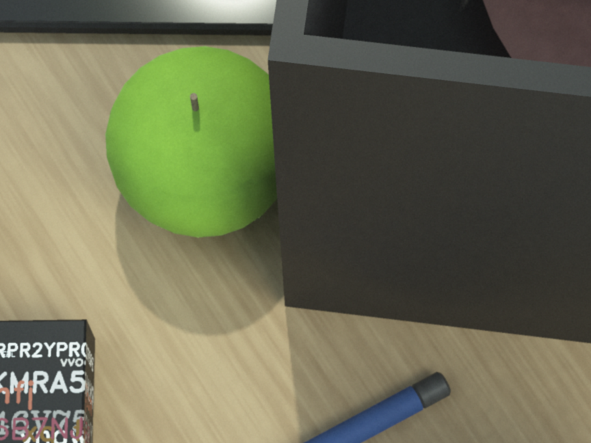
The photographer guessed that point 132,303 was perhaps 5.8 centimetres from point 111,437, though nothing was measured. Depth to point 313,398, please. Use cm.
65.9

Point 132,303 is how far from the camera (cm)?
67.2

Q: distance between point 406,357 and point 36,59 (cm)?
18.5

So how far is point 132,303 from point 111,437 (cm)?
5.1

